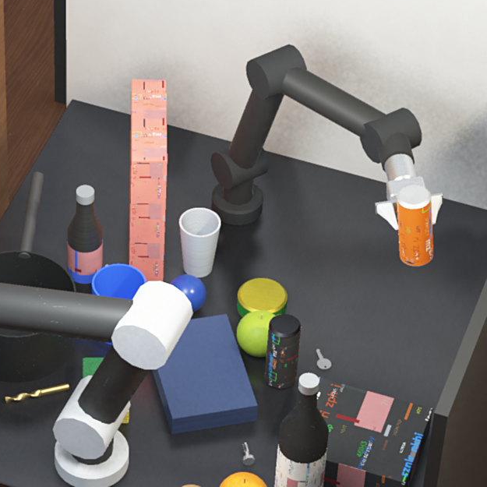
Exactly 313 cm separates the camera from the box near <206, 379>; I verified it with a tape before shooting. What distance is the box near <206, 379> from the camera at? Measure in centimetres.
313 cm.

